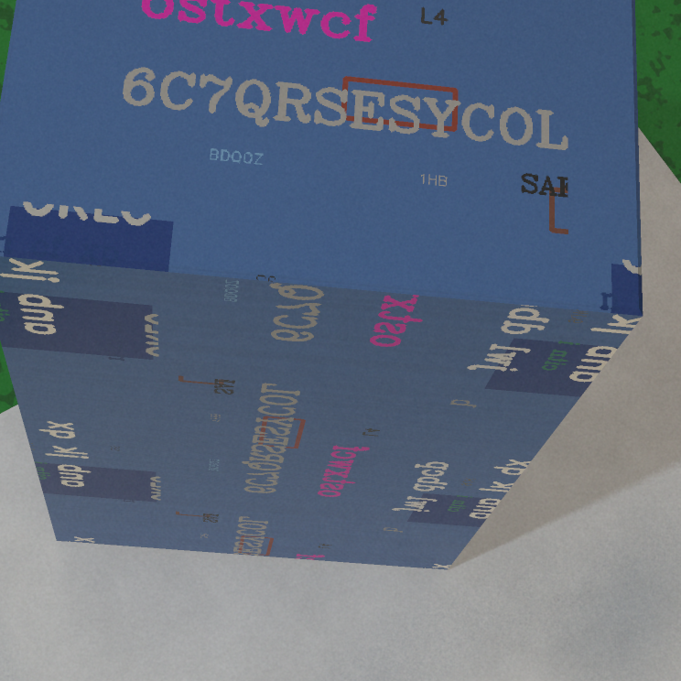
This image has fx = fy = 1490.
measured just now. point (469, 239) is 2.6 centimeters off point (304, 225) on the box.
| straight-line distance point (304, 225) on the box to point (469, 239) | 2.6 centimeters |
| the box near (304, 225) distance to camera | 23.2 centimeters |
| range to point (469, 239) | 23.4 centimeters |
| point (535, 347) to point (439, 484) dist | 8.3 centimeters |
